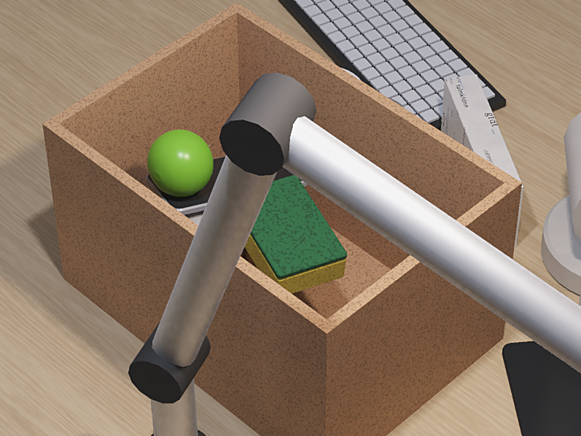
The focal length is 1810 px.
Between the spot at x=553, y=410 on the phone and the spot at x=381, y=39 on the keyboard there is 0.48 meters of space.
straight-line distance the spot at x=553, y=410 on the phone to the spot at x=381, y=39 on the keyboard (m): 0.48
